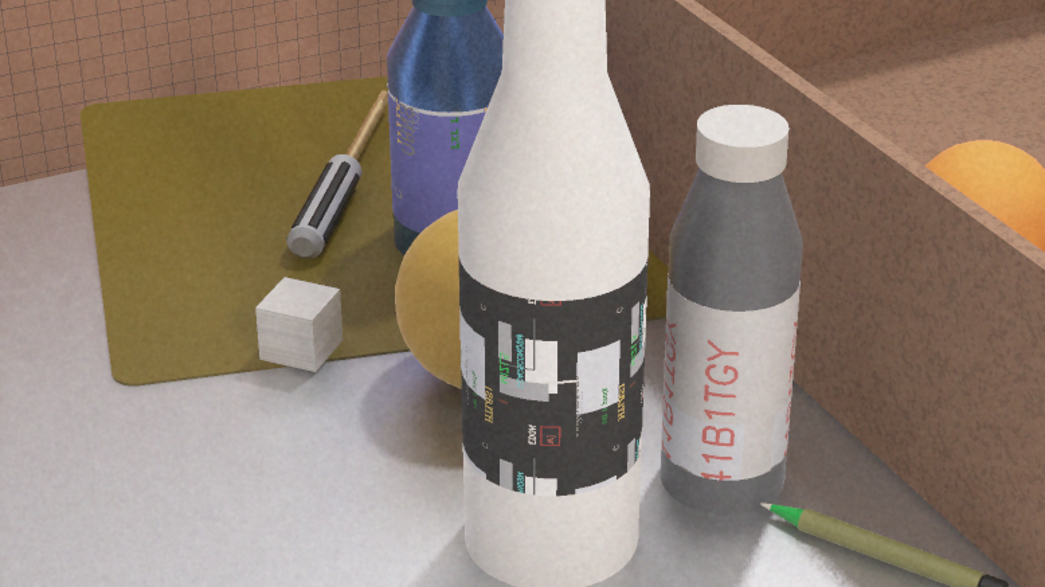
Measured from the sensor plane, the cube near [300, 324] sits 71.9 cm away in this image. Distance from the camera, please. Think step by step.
Depth ≈ 71.9 cm (your figure)
Answer: 71.9 cm
